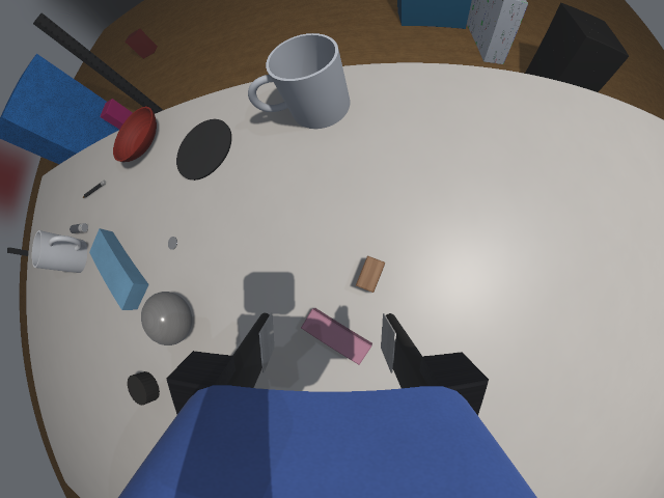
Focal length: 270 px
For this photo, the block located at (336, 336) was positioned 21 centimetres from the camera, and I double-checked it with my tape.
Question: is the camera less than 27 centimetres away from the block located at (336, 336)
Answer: Yep

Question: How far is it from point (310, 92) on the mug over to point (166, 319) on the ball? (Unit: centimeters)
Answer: 23 centimetres

